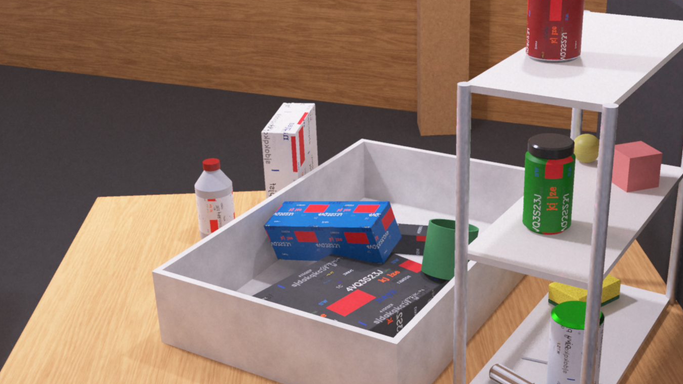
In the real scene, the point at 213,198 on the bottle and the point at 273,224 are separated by 17.9 centimeters, point to point.
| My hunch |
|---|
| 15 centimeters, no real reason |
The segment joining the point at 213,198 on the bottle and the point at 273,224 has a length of 17.9 centimeters.
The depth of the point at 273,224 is 152 centimeters.
